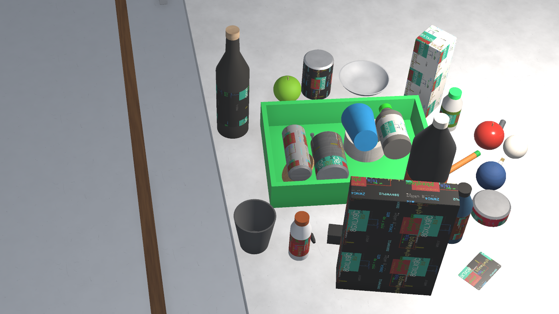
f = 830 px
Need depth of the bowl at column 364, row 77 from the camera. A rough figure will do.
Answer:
~213 cm
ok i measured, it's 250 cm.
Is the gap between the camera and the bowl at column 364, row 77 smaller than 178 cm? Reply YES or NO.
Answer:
NO
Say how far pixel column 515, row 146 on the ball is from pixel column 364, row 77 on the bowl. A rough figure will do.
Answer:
~50 cm
